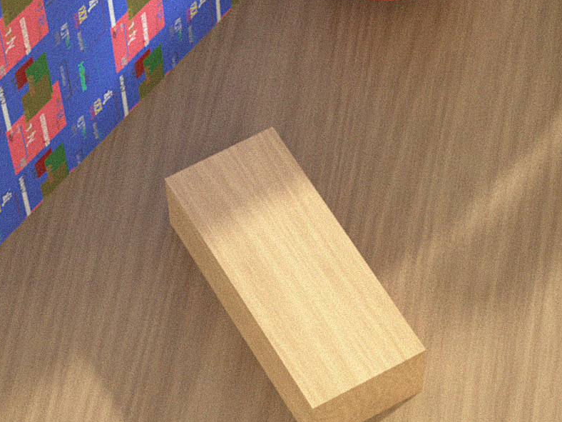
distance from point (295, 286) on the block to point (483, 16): 15.5 cm
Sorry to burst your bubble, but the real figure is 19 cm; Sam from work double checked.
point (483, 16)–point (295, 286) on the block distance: 19 cm
